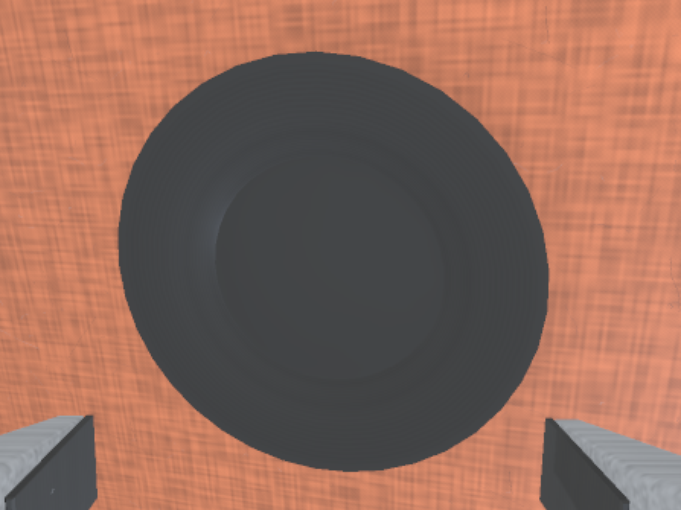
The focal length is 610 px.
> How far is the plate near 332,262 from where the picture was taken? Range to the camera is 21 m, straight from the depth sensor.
I think there's been a mix-up: it looks like 21.4 centimetres, not 21 m.
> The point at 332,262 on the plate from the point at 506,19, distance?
Approx. 9.4 centimetres
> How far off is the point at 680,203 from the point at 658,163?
Approx. 1.4 centimetres
